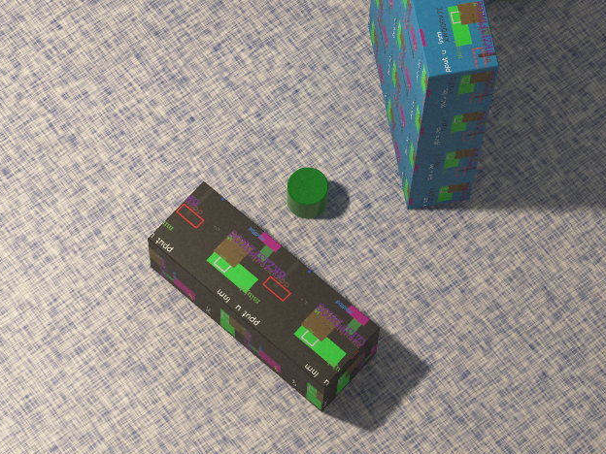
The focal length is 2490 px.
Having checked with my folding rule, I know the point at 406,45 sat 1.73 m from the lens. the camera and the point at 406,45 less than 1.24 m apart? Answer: no
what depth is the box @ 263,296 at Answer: The depth is 1.78 m.
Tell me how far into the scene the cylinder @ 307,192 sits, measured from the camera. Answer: The depth is 1.84 m.
